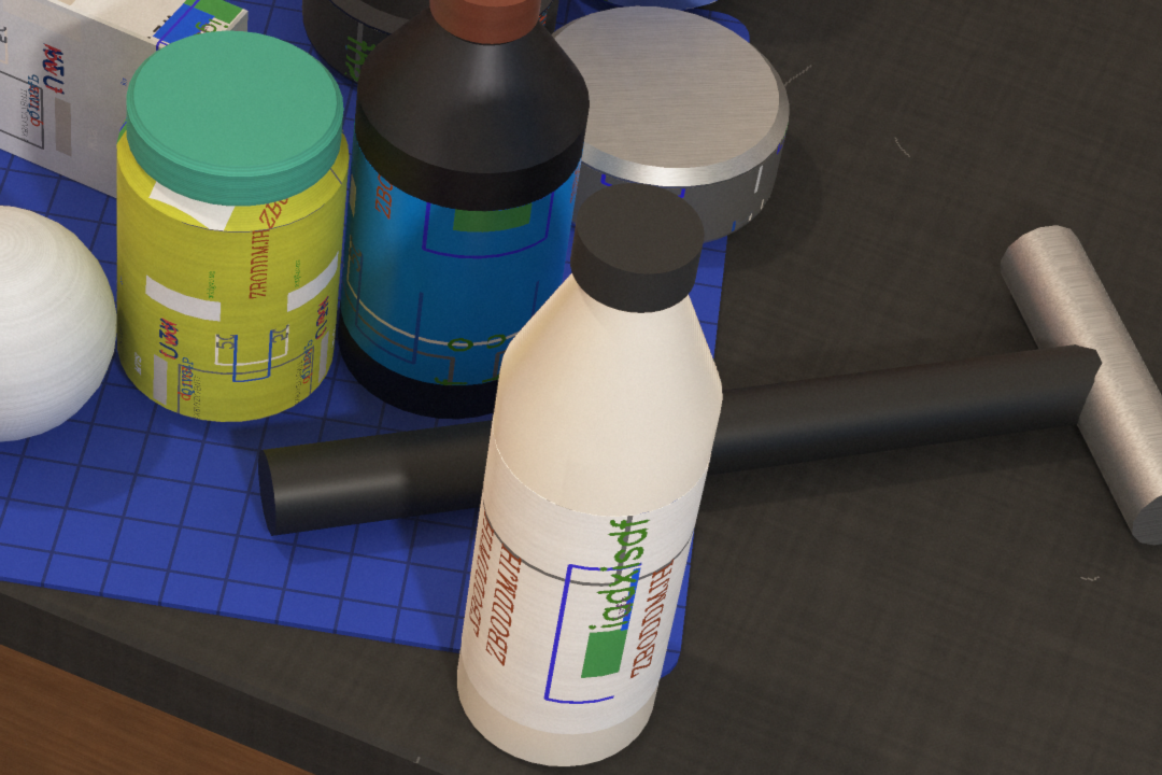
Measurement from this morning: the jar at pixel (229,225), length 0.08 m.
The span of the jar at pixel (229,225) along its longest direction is 0.08 m.
